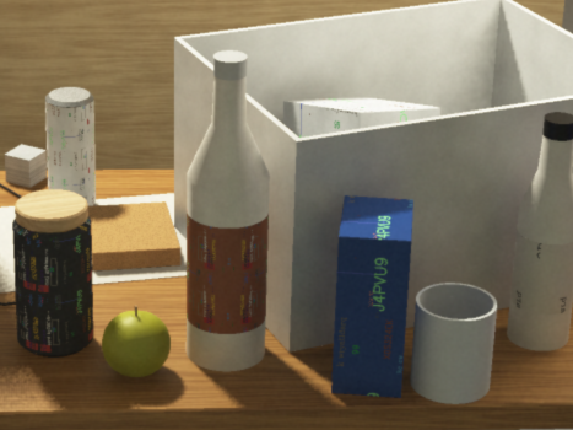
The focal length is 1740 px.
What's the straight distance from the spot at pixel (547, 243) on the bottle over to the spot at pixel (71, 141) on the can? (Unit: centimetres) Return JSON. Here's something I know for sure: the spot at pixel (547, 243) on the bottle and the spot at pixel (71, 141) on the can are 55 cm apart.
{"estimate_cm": 55}
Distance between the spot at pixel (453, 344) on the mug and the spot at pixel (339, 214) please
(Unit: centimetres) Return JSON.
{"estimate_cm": 17}
